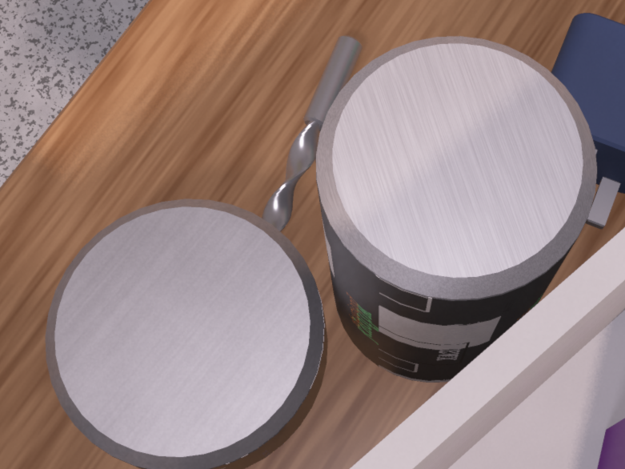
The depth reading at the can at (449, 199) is 0.245 meters.
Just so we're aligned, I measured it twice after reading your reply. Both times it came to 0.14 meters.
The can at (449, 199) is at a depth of 0.14 meters.
